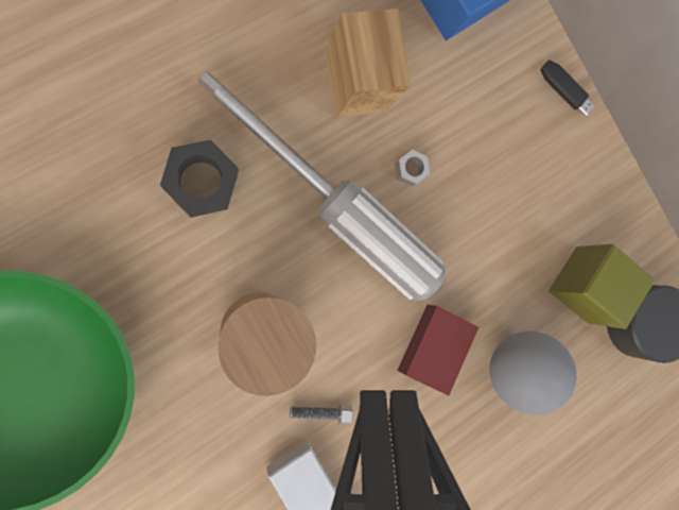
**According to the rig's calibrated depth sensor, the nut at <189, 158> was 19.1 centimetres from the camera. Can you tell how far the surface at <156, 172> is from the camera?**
19.9 centimetres

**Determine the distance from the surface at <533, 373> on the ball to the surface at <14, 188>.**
20.2 centimetres

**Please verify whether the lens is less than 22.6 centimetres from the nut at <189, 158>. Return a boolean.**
True

